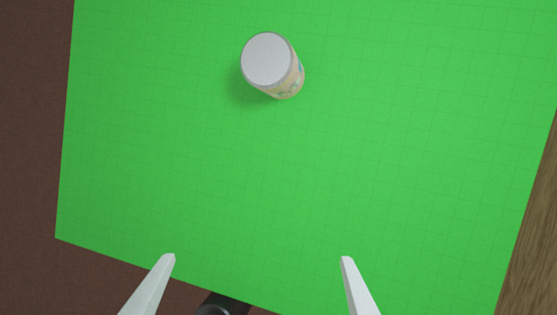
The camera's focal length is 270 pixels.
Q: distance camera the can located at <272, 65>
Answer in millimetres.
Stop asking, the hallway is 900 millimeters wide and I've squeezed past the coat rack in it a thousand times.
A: 343 millimeters.
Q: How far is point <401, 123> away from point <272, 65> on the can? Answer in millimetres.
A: 222 millimeters.
